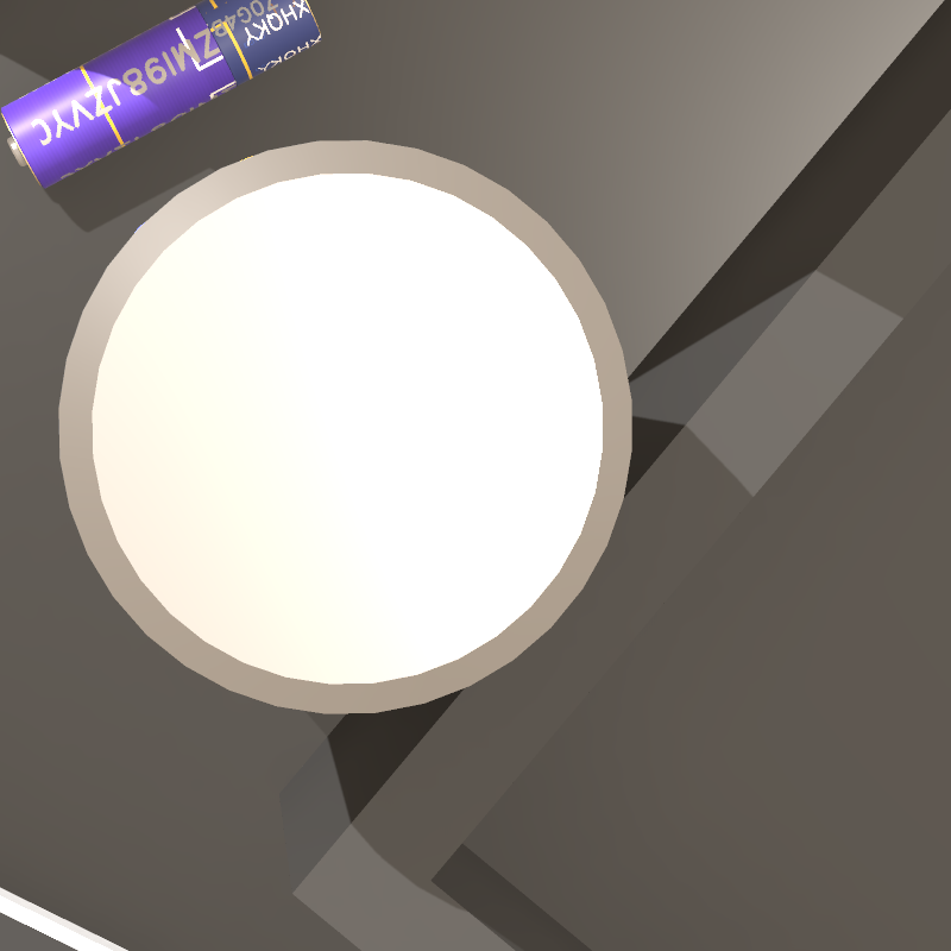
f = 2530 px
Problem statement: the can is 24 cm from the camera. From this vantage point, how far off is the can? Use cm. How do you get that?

Distance ≈ 24.0 cm (your figure)
No estimate is needed, so the answer is 24.0 cm.
